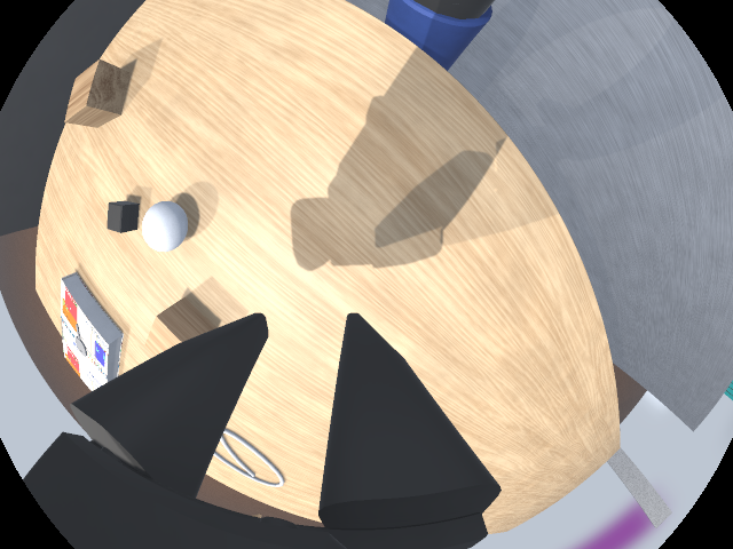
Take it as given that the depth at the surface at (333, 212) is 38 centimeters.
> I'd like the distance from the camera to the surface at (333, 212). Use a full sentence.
The distance from the camera to the surface at (333, 212) is 38 centimeters.
